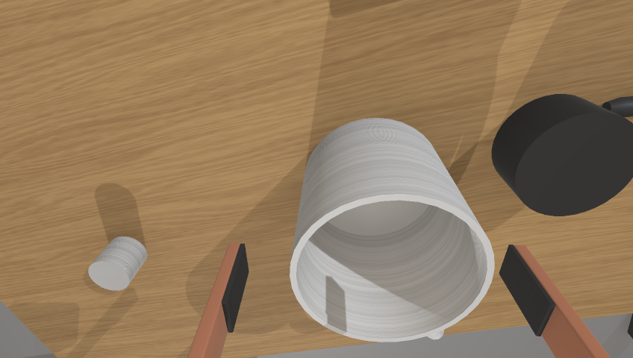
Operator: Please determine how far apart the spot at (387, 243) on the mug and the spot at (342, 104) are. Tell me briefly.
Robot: approx 3.9 inches
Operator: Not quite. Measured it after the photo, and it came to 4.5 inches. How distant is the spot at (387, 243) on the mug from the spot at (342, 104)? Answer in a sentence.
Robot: It comes to 4.5 inches.
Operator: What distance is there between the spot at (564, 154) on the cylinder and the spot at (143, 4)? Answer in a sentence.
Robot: It comes to 10.6 inches.
